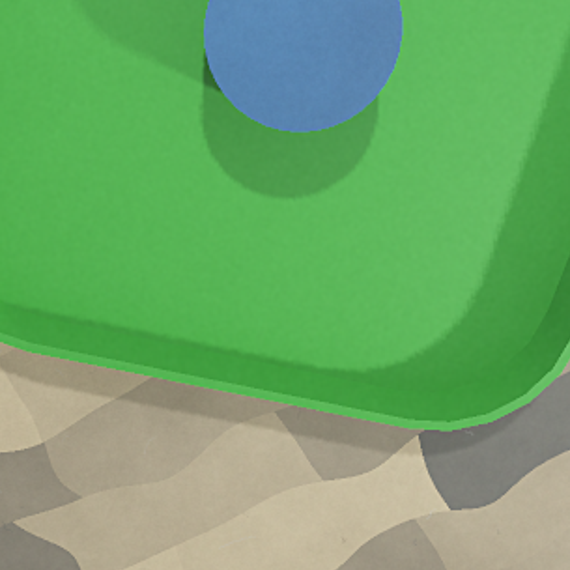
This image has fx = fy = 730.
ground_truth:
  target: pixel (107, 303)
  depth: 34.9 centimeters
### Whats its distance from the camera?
34.9 centimeters

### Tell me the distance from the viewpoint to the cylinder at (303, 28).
Approx. 27.2 centimeters

